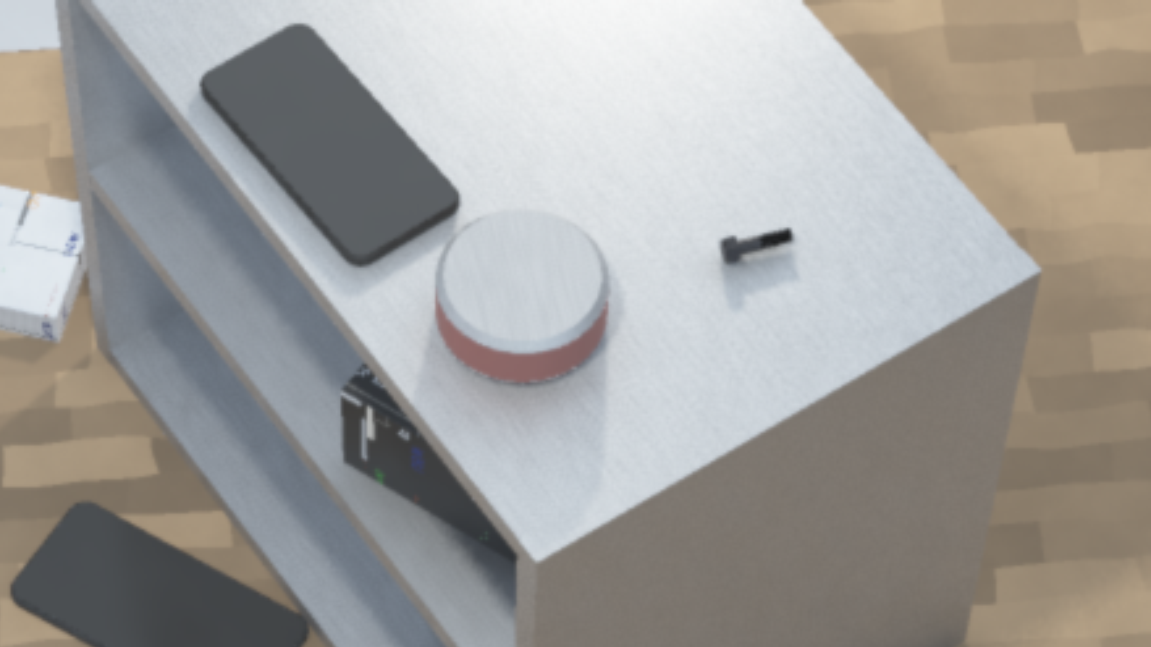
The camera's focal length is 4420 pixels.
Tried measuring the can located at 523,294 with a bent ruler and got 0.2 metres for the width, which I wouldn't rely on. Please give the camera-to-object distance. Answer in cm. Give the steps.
Actual size ≈ 8.3 cm
Edges: (436, 295), (606, 295)
Size in pixels = 606 − 436 = 170 px
Depth = focal length × actual size / size in pixels = 4420 × 8.3 / 170 = 215.8 cm
